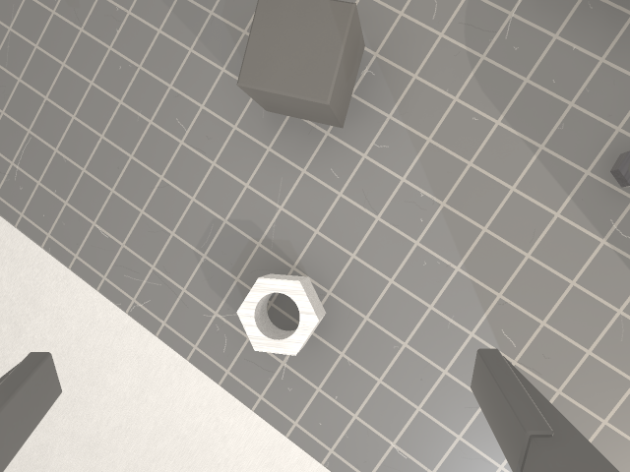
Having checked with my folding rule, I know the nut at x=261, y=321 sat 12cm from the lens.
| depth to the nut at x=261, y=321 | 12cm. |
